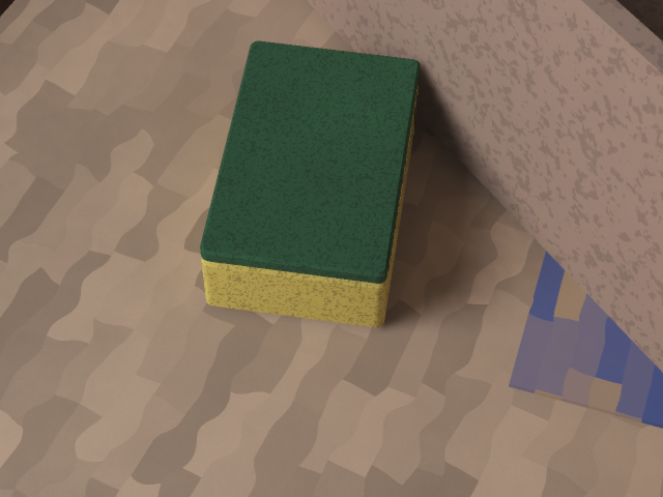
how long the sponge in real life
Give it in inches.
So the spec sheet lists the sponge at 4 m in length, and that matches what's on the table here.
That 4 m doesn't fit this picture. I'd estimate 4 inches.
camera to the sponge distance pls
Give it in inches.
19.6 inches
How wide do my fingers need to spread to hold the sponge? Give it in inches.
2.5 inches
